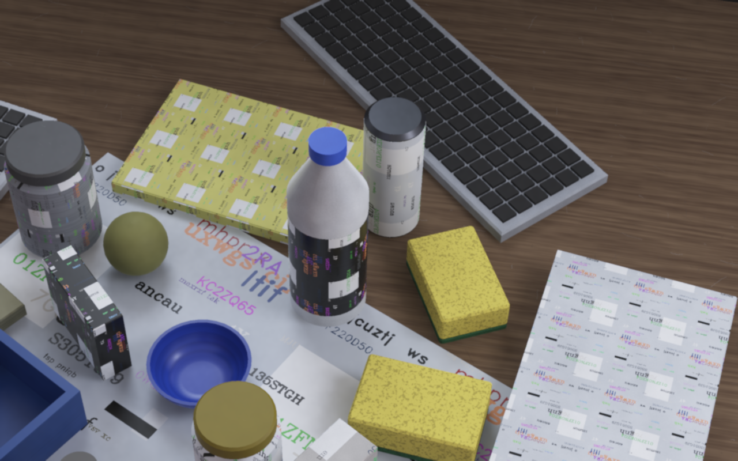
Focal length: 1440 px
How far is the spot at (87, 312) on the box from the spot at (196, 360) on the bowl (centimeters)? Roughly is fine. 11
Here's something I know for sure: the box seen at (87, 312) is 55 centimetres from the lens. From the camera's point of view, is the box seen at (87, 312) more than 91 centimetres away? no
